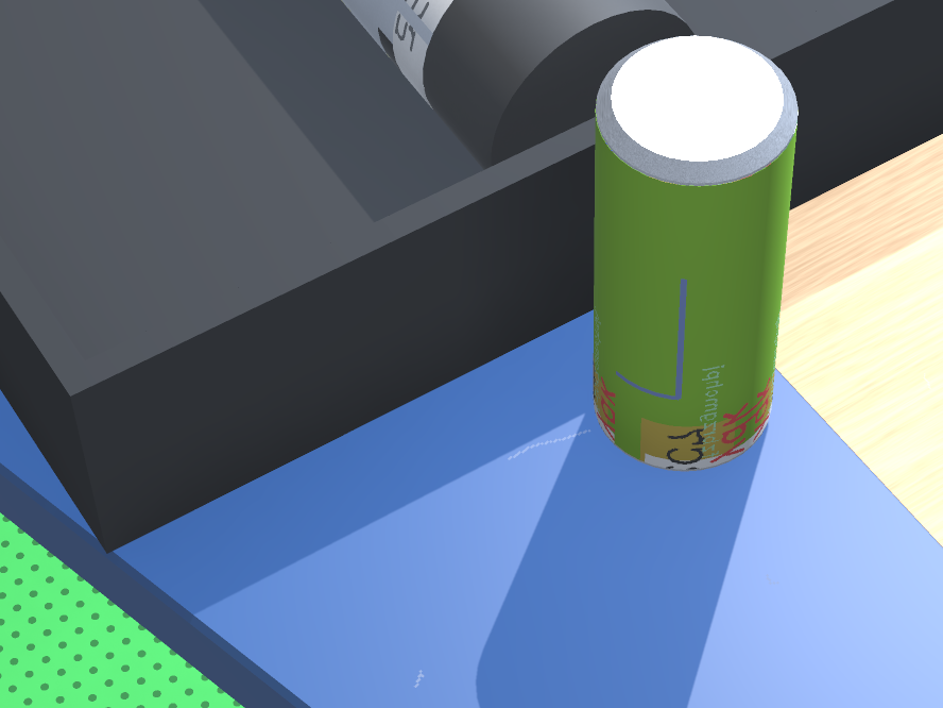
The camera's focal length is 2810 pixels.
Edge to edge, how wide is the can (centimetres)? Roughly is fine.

Roughly 5 cm.

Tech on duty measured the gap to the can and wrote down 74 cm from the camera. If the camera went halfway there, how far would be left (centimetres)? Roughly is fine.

37 cm.

